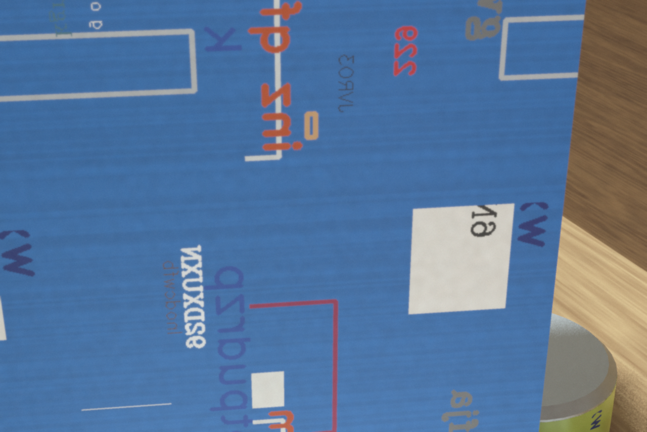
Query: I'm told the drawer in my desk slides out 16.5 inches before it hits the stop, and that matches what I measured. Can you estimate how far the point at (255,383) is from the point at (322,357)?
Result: 0.9 inches
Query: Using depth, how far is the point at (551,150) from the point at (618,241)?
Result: 69.6 inches
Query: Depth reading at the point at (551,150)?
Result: 14.3 inches
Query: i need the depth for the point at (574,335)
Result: 20.9 inches
